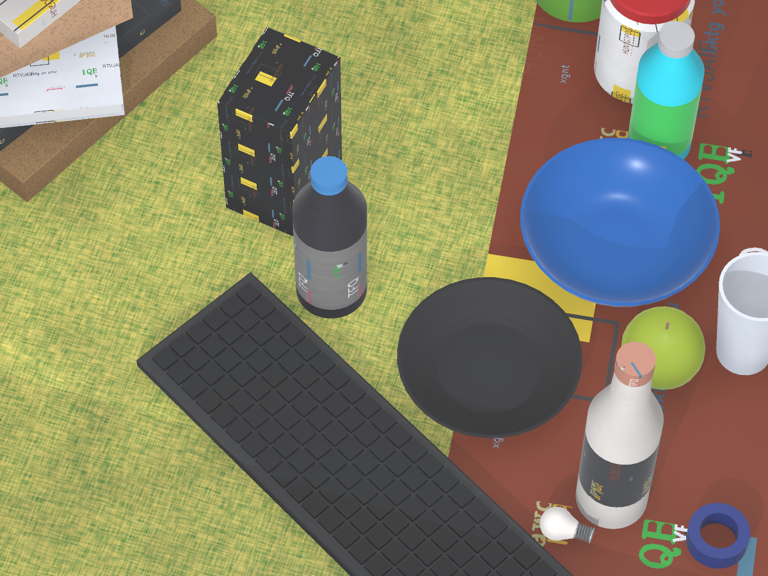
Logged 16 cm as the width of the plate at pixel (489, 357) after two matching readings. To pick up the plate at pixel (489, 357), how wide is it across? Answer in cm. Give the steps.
Actual span = 16.0 cm (from the question)
There's nothing to calculate: the width is 16.0 cm.
